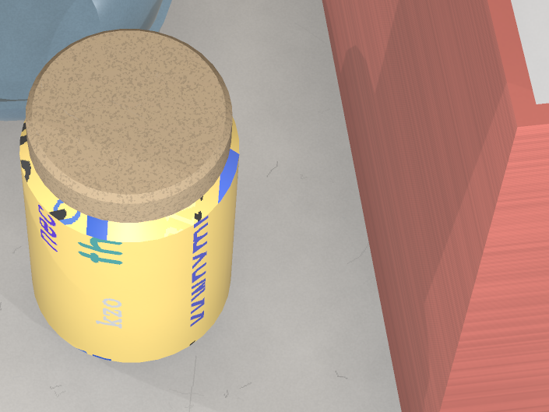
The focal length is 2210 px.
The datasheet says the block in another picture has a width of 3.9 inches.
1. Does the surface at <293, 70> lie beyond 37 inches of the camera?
no
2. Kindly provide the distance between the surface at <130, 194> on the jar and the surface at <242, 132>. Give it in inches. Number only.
5.6
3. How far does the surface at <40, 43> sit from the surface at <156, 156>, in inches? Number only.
6.1
